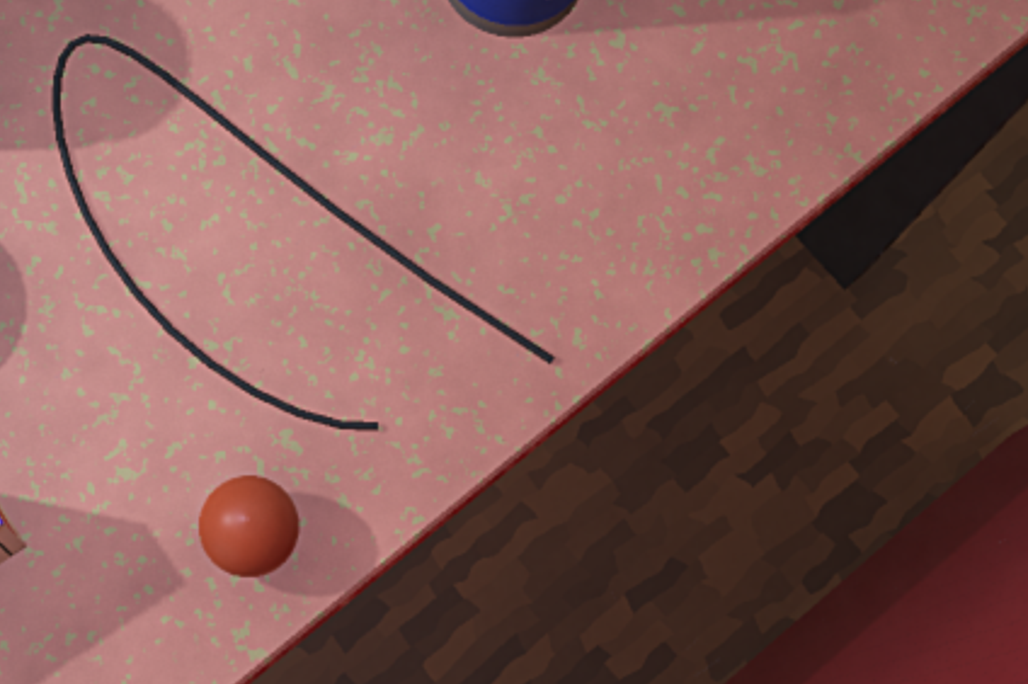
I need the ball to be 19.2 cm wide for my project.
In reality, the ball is 4 cm wide.
